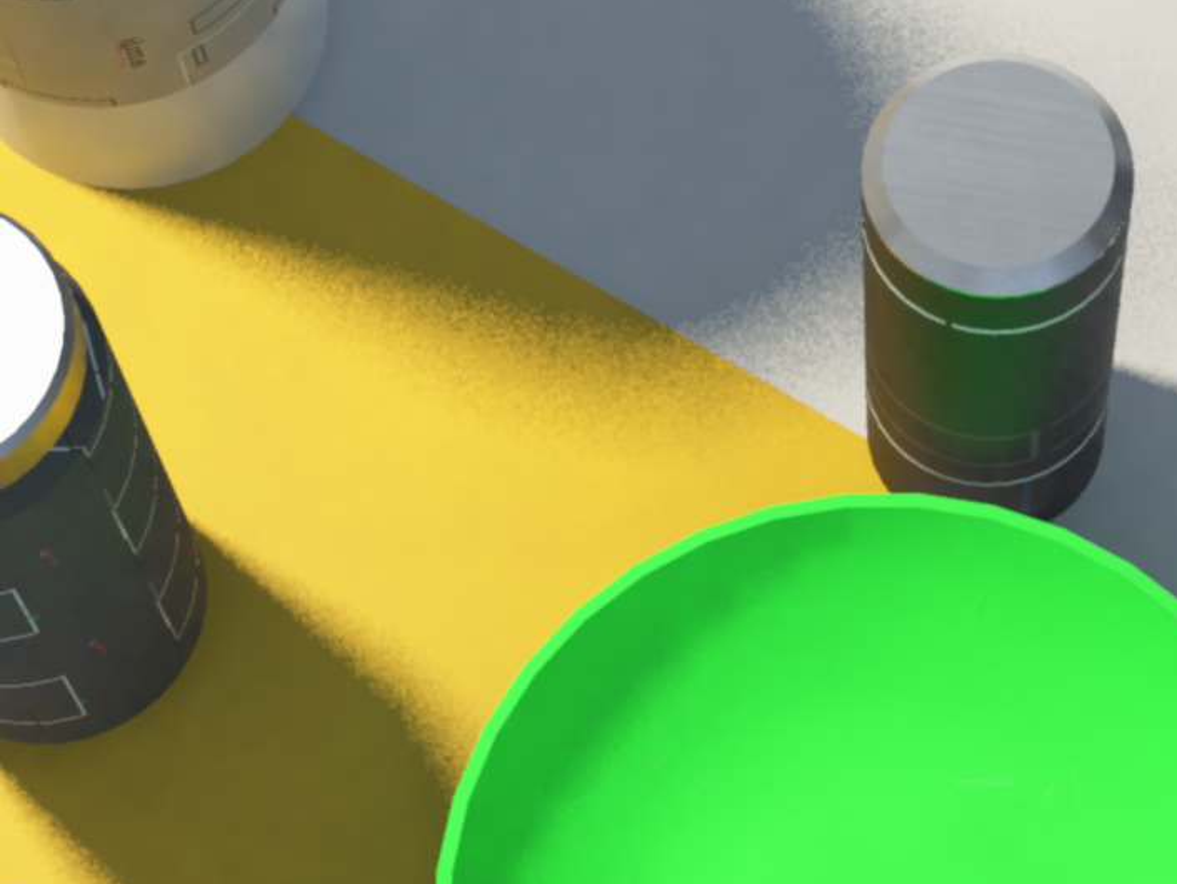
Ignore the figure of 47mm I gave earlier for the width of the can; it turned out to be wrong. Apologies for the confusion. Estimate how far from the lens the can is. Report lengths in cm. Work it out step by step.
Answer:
Physical size ≈ 5.1 cm
Endpoints: (864, 268), (1119, 298)
Apparent size = √((1119 − 864)² + (298 − 268)²) = 257 px
Focal length ≈ 3940 px
Distance from the camera = focal length × physical size ÷ apparent size = 3940 × 5.1 ÷ 257 = 78.2 cm
